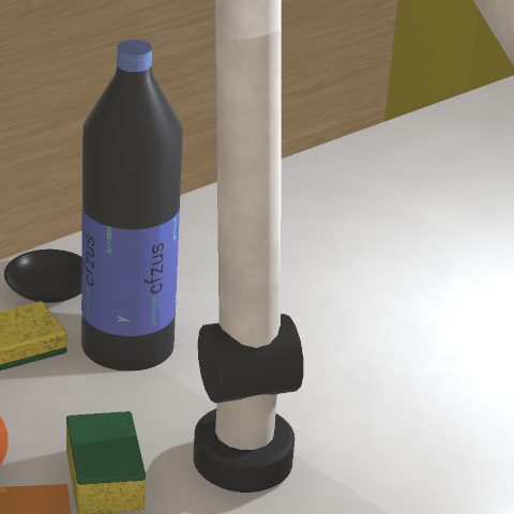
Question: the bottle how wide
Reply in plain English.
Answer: For the bottle, the width is 0.09 m.

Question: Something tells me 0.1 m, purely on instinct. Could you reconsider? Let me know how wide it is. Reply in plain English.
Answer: The width across the bottle works out to 0.09 m.

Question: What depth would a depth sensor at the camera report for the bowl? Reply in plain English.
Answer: The bowl is at a depth of 1.77 m.

